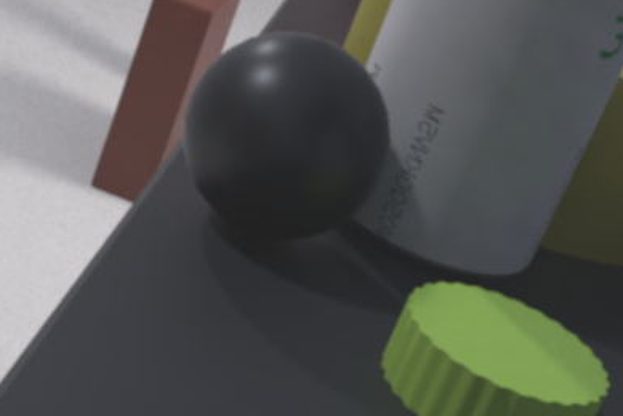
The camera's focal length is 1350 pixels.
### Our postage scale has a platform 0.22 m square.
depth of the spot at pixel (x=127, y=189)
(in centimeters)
198.7

